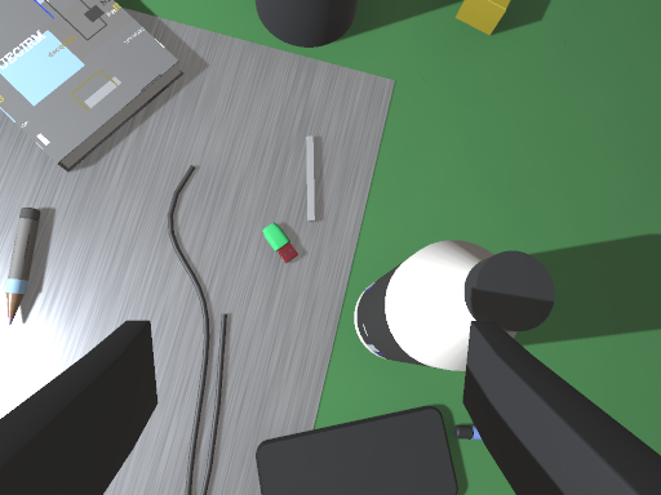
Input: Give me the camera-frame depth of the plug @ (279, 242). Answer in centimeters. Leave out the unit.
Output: 37.4
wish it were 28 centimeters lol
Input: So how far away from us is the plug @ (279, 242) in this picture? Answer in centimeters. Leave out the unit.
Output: 37.4
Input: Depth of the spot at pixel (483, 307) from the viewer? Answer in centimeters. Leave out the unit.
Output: 17.6
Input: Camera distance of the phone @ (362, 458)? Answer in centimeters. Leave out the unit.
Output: 34.9
